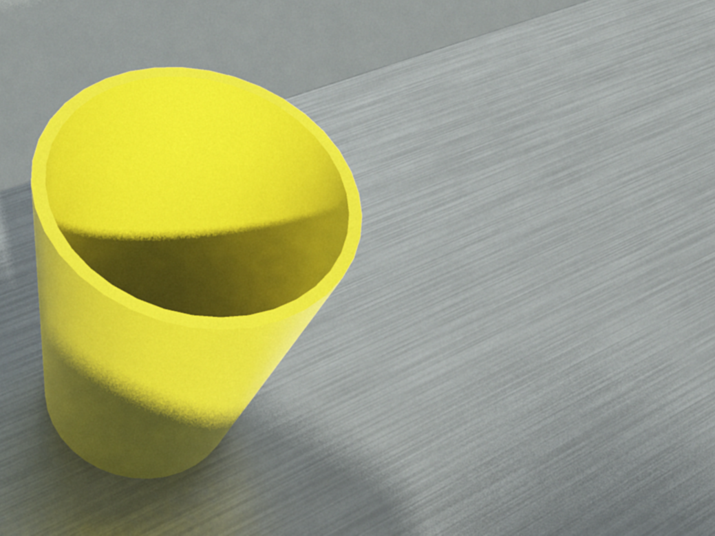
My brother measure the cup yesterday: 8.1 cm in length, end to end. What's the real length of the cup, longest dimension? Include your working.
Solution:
Real size = 8.1 cm, as given
There's nothing to calculate: the length is 8.1 cm.
